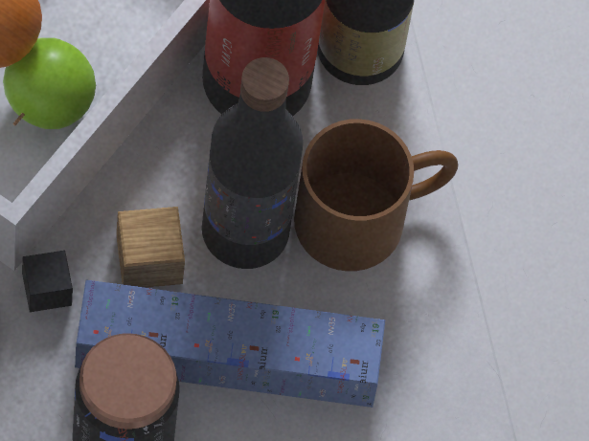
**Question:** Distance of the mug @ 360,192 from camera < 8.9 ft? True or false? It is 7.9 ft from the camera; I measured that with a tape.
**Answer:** True.

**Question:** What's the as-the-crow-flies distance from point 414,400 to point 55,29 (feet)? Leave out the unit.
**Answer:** 0.9

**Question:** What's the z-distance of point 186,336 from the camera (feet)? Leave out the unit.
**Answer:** 7.7

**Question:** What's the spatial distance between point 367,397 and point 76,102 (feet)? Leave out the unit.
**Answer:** 0.7

